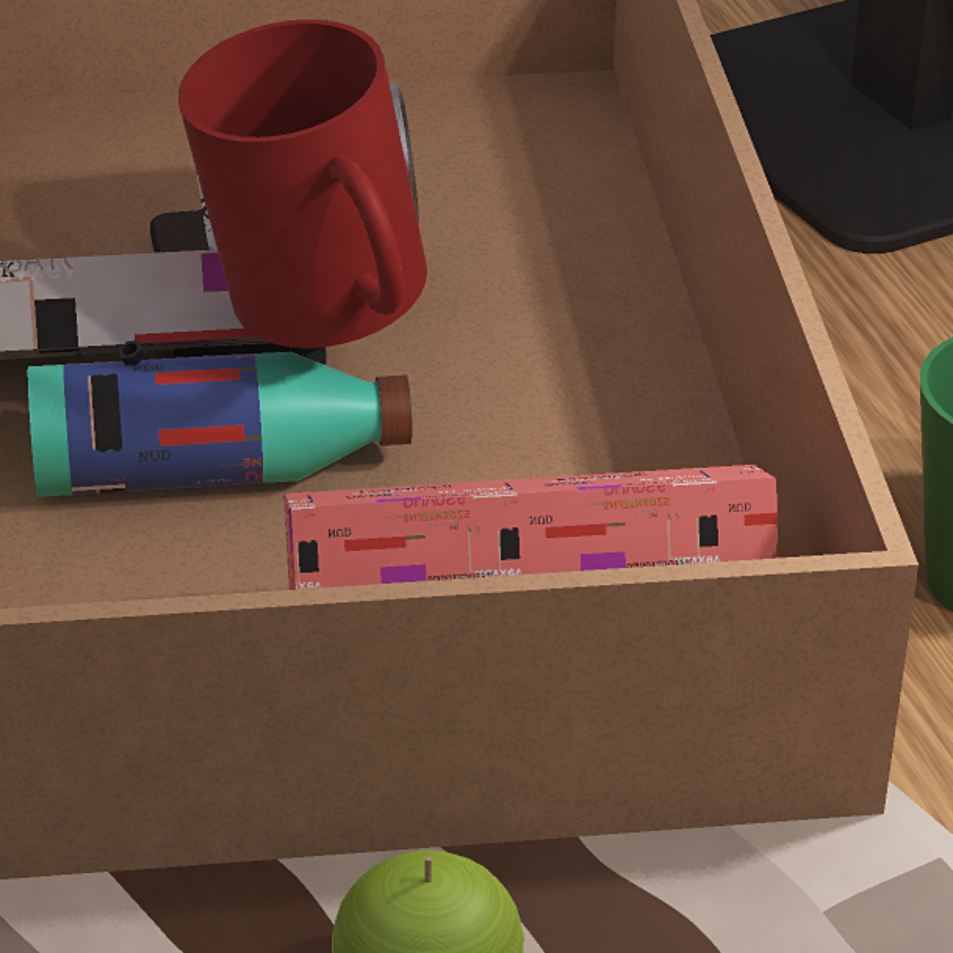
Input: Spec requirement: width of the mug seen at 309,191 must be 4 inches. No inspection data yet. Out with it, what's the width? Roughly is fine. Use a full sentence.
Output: The mug seen at 309,191 measures 3 inches across.
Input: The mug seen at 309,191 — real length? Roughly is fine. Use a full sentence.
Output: The span of the mug seen at 309,191 along its longest direction is 5 inches.
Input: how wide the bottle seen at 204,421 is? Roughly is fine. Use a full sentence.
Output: In reality, the bottle seen at 204,421 is 2 inches wide.
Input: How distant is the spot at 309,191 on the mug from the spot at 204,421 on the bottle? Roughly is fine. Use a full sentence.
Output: In the real scene, the spot at 204,421 on the bottle and the spot at 309,191 on the mug are separated by 5 inches, point to point.
